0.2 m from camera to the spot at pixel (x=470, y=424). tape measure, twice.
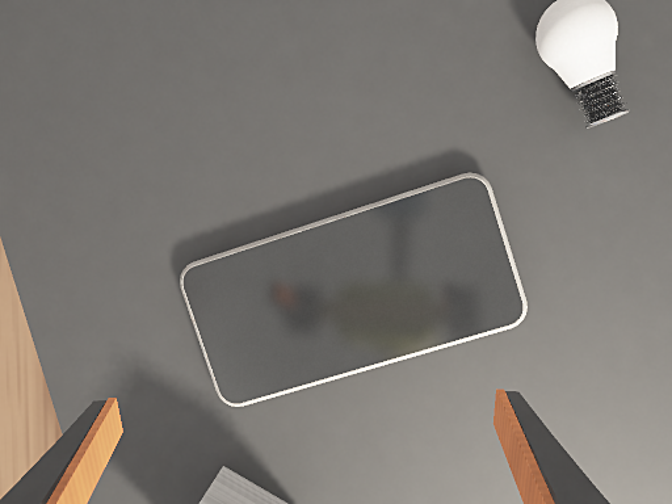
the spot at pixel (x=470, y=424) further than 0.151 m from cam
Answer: yes
